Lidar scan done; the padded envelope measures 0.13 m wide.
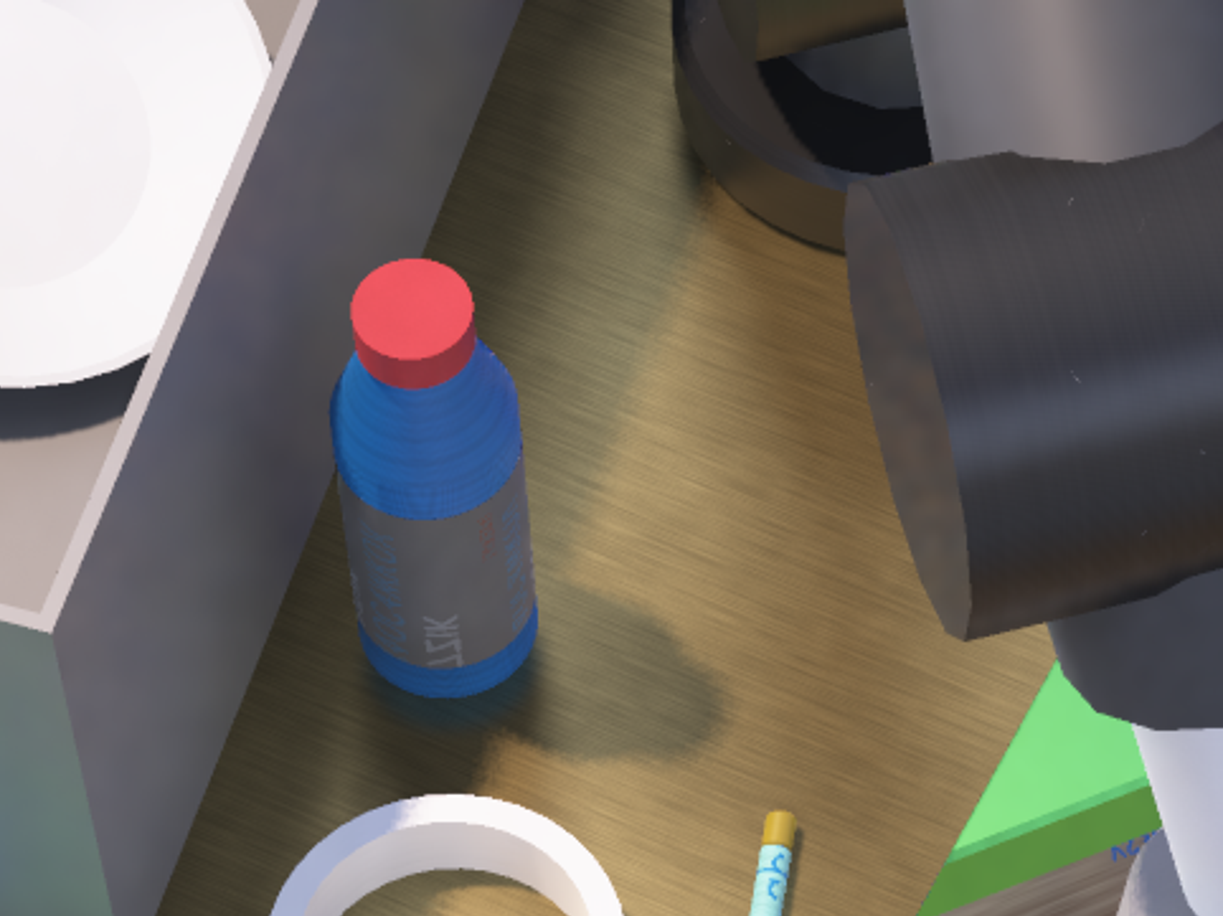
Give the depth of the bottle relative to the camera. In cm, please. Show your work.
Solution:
Actual size ≈ 4.7 cm
Endpoints: (341, 489), (524, 466)
Apparent size = √((524 − 341)² + (489 − 466)²) = 184 px
Focal length ≈ 6440 px
Depth = focal length × actual size ÷ apparent size = 6440 × 4.7 ÷ 184 = 164.5 cm
